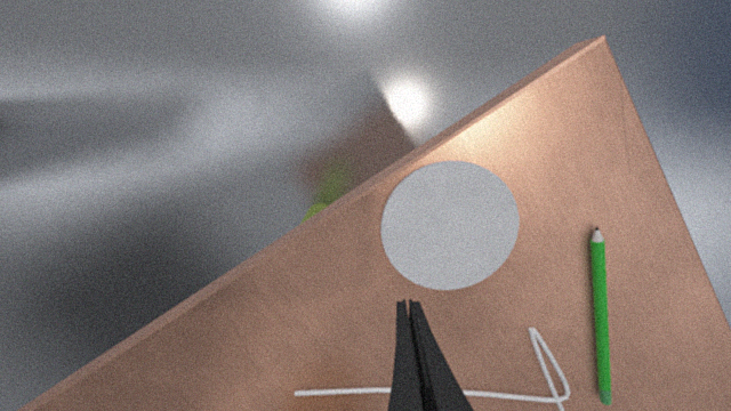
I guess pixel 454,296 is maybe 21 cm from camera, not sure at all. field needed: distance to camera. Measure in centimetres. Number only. 23
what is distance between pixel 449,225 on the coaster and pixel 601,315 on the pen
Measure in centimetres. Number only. 12
